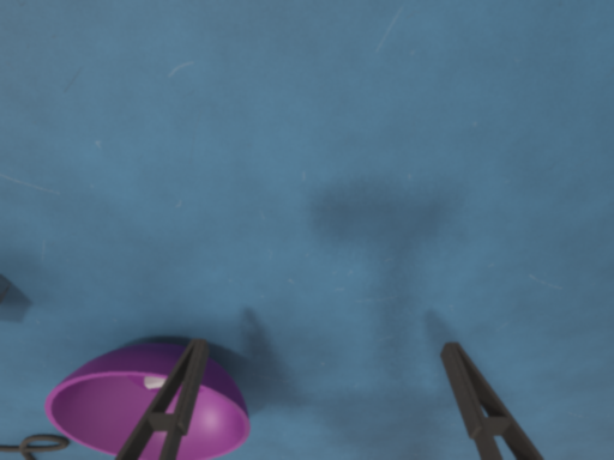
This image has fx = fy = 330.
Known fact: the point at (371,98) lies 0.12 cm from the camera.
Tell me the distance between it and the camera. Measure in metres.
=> I think there's been a mix-up: it looks like 0.119 metres, not 0.12 cm.
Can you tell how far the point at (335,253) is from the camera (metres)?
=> 0.162 metres
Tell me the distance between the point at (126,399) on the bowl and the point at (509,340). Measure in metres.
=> 0.249 metres
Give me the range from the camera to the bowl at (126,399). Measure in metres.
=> 0.222 metres
